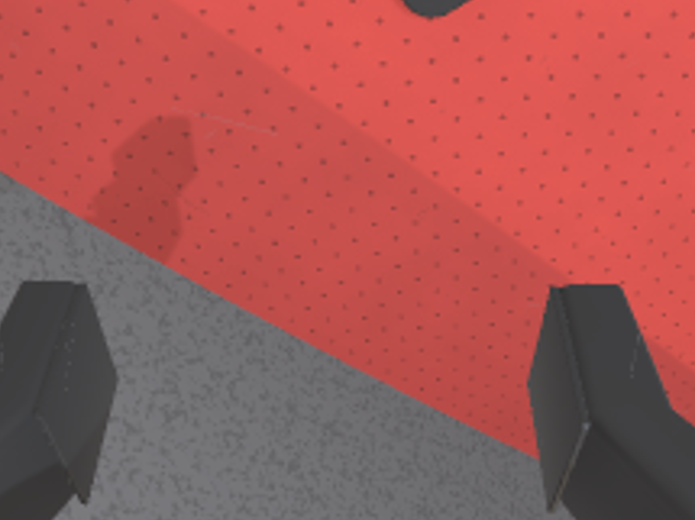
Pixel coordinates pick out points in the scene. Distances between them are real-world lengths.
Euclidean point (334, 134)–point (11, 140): 143 millimeters
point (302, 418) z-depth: 777 millimeters
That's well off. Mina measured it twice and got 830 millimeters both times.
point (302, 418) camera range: 830 millimeters
